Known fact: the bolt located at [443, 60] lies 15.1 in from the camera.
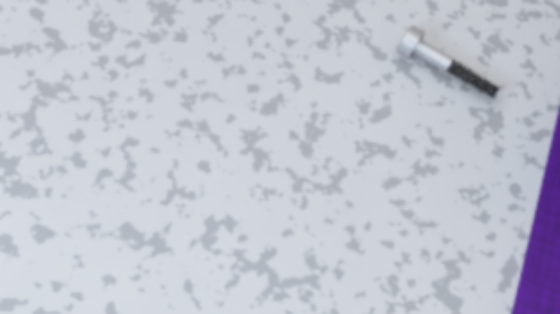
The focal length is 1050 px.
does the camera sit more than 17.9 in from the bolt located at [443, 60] No.
